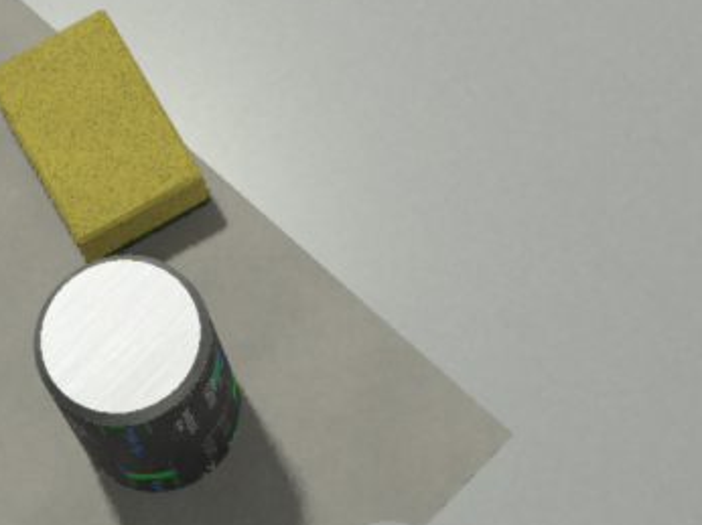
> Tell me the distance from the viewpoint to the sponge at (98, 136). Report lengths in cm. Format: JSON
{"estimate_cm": 130}
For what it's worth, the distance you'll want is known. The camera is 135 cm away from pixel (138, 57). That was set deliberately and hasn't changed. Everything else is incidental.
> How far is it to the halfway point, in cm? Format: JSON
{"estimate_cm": 67.5}
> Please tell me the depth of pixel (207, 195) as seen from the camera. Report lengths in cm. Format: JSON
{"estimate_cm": 131.3}
